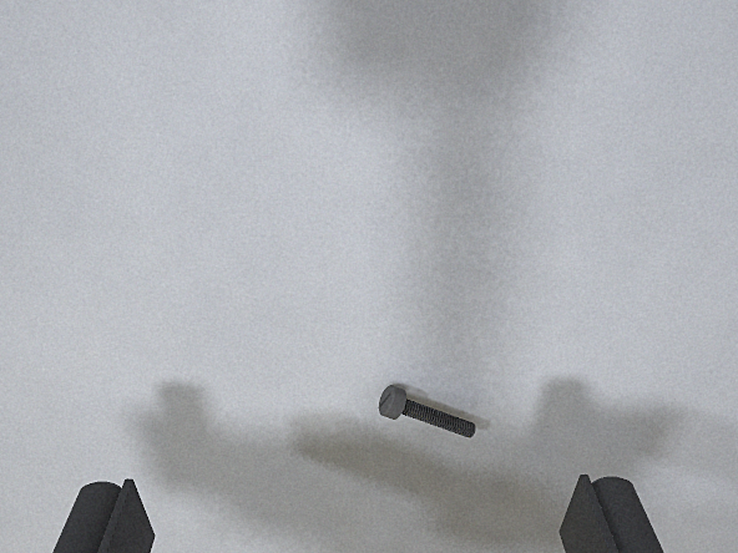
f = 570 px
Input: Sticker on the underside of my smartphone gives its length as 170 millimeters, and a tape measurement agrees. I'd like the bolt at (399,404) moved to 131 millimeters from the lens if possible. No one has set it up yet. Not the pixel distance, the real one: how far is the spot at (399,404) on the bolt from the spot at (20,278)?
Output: Roughly 87 millimeters in a straight line.
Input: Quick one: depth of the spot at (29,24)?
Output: 89 millimeters or so.
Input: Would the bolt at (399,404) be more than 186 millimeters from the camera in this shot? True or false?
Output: false
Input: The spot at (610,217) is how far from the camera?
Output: Estimated at 112 millimeters.
